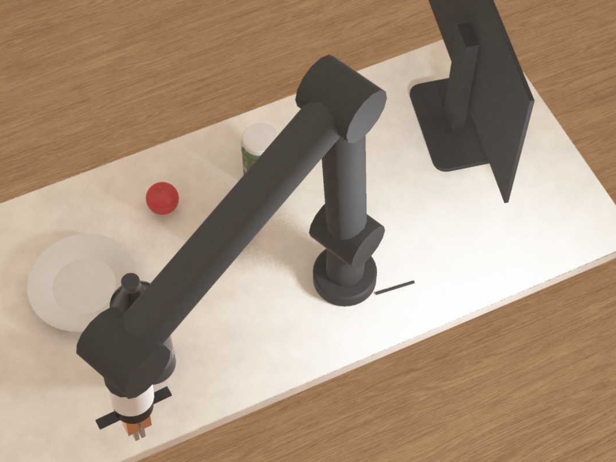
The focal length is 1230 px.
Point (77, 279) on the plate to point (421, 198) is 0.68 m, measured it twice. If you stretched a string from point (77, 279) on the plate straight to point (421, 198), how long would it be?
It's 0.68 m, as stated.
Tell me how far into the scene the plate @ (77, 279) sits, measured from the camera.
2.31 m from the camera.
